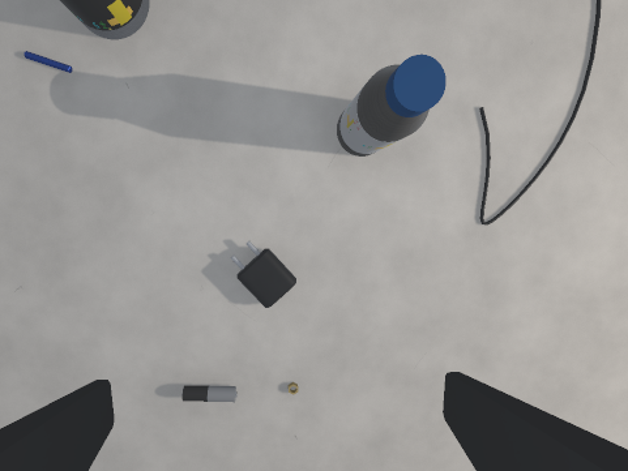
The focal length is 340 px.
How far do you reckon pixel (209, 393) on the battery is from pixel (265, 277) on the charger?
~4.9 inches
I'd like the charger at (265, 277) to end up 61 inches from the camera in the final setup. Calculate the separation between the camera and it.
~11.7 inches
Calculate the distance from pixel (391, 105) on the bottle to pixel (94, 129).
~9.7 inches
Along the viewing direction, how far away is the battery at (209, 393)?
~12 inches
